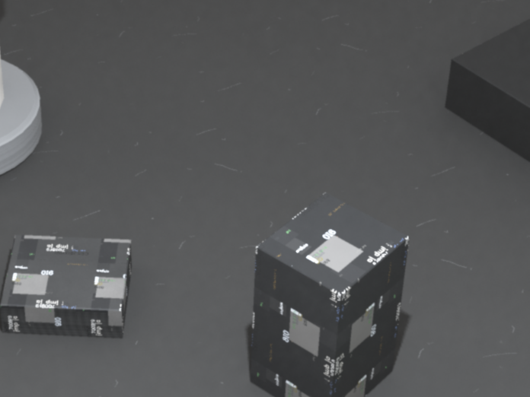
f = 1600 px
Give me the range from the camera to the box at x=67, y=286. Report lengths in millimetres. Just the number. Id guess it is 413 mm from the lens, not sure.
1115
